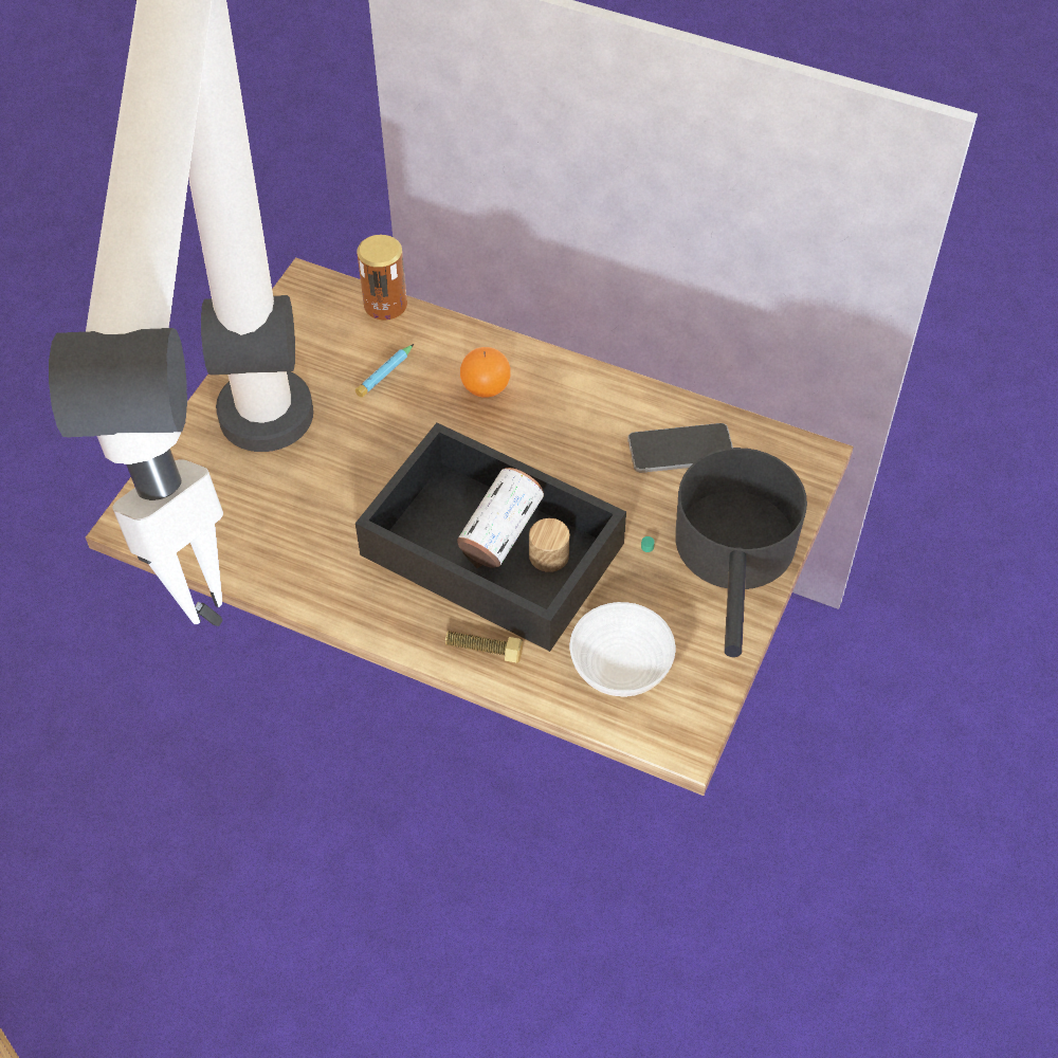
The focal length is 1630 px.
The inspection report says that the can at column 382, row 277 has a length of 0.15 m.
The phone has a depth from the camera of 2.64 m.
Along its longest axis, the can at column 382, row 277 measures 0.15 m.
